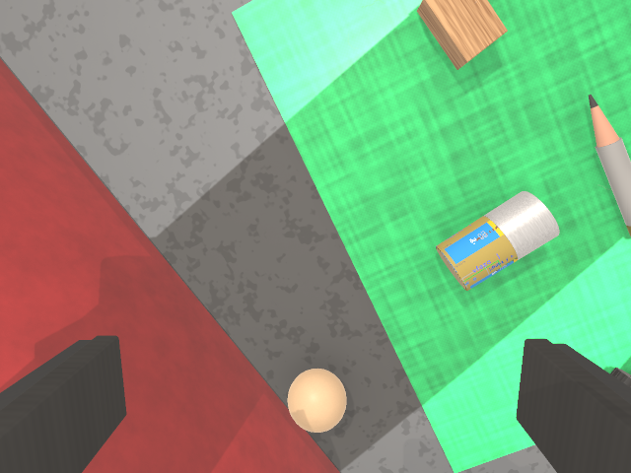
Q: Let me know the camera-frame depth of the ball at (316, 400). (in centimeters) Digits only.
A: 23.9
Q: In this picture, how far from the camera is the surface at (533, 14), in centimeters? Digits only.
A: 22.4
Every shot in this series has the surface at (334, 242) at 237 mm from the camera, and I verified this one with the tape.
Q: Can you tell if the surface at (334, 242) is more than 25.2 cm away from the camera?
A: No.
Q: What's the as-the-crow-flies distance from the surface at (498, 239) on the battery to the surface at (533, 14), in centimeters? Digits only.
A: 12.4
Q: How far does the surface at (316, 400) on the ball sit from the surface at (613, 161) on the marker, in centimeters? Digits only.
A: 21.1
